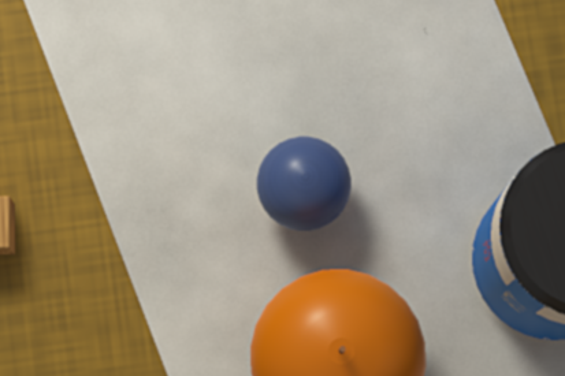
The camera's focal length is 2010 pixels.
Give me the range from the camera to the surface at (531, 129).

0.934 meters

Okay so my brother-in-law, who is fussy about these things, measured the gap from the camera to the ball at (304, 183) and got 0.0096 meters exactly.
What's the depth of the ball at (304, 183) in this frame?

About 0.885 meters, going by the photo. Is 0.0096 meters a typo?

